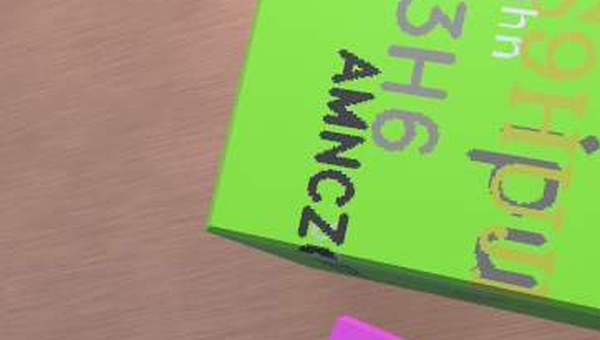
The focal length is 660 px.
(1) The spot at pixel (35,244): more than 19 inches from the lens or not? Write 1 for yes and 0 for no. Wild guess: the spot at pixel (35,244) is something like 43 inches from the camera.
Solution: 0
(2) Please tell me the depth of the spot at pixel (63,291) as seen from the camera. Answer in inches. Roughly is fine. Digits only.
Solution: 8
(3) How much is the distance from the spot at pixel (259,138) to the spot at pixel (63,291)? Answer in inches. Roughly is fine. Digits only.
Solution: 5
